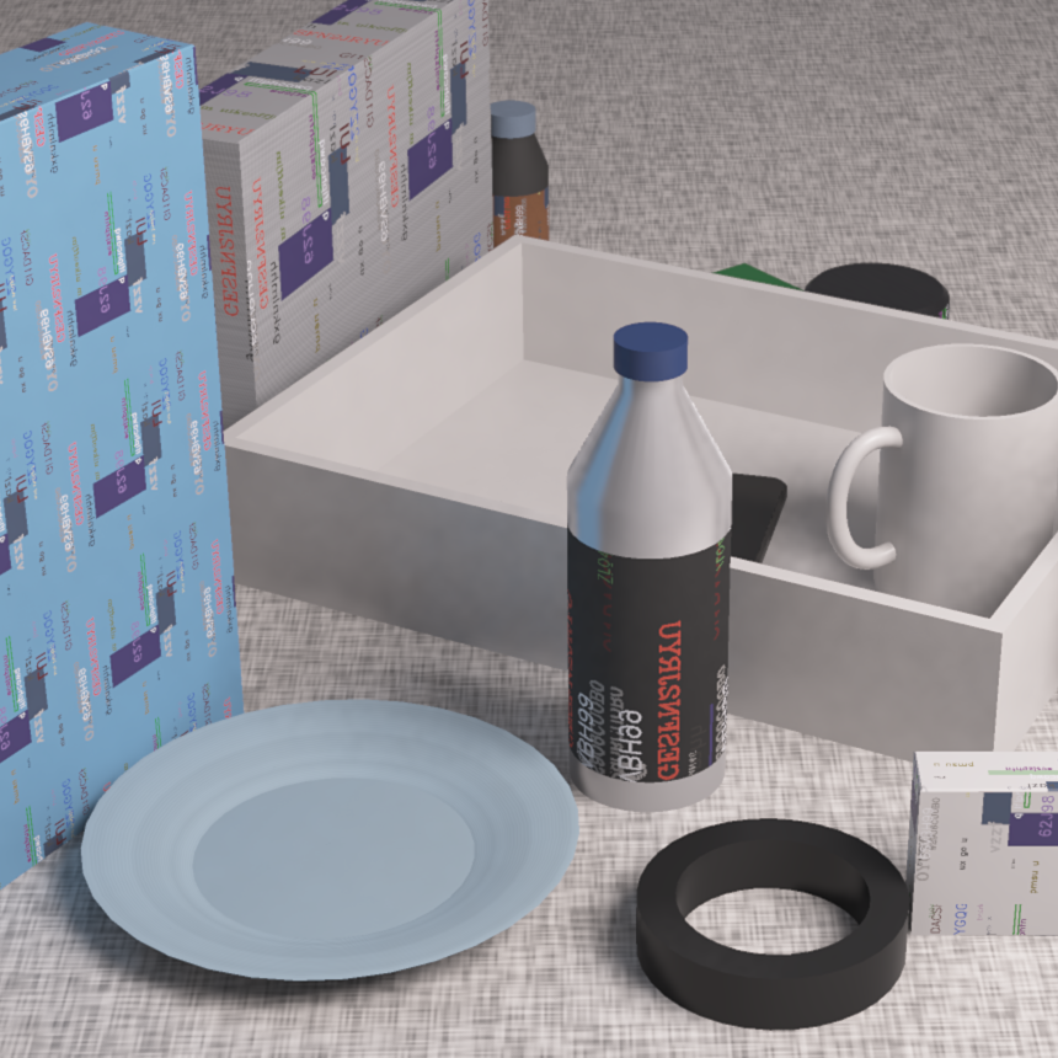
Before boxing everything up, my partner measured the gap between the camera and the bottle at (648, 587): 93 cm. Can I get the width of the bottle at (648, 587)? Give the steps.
Depth = 93.0 cm, as given
Opposite edges: (567, 567), (730, 567)
Size in the image = 730 − 567 = 163 px
Focal length ≈ 2690 px
Physical size = depth × size in the image / focal length = 93.0 × 163 / 2690 = 5.6 cm
